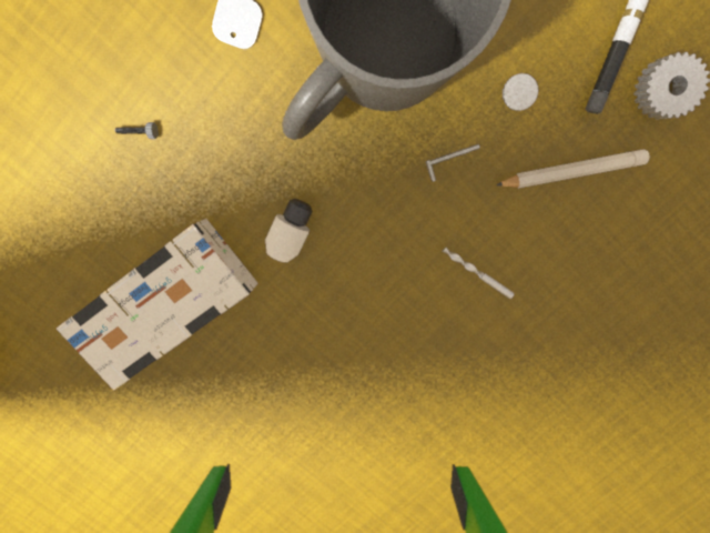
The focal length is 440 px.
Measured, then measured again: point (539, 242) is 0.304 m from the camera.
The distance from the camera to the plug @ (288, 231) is 0.281 m.
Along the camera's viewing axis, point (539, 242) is 0.304 m out.
